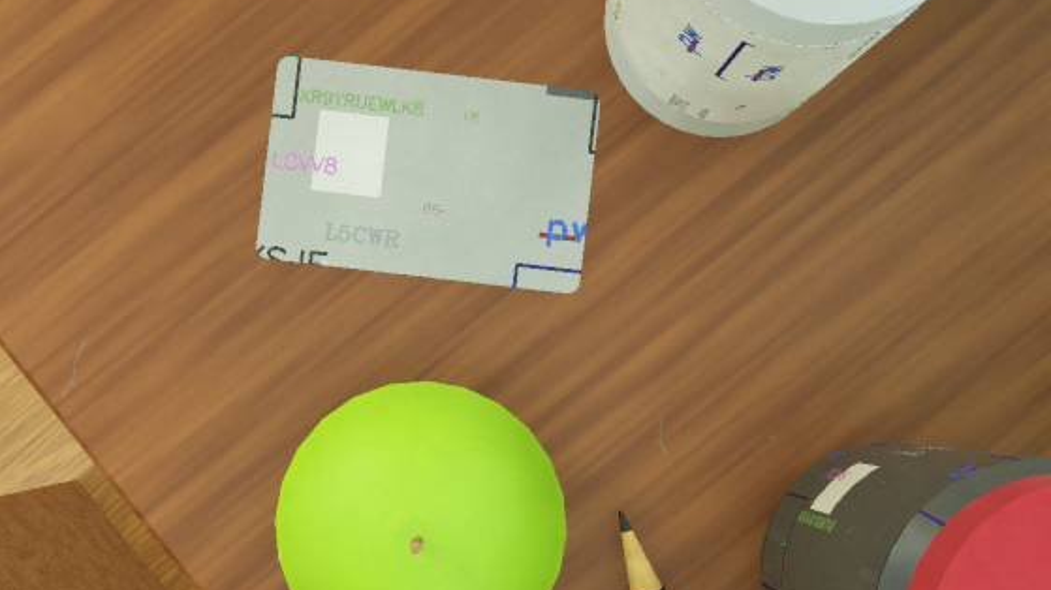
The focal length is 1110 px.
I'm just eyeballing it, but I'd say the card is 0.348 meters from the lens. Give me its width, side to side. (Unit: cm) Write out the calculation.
Depth ≈ 29.3 cm
Opposite edges: (416, 274), (440, 74)
Apparent span = sqrt((440 - 416)^2 + (274 - 74)^2) = 201 px
Real span = depth * apparent span / focal length = 29.3 * 201 / 1110 = 5.3 cm
